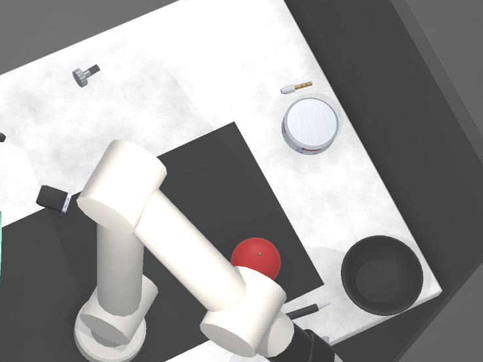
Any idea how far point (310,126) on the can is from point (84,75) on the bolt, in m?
About 0.36 meters, straight-line.

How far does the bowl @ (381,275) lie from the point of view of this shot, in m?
3.38 meters from the camera.

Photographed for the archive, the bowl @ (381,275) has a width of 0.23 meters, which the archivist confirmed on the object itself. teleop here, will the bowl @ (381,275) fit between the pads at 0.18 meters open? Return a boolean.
False

